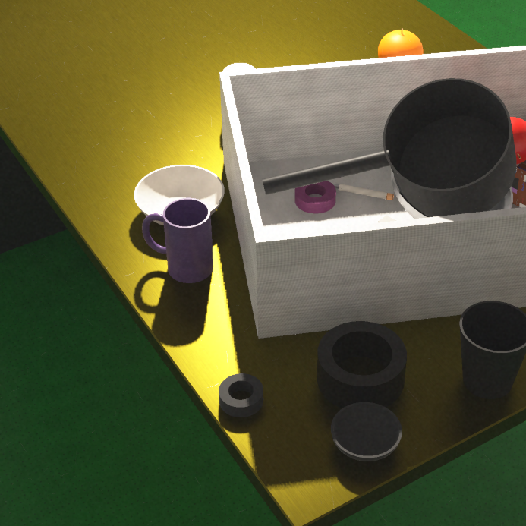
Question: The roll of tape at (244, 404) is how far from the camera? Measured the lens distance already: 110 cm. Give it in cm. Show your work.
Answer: Depth ≈ 110.0 cm (from the question)
So the depth is 110.0 cm.
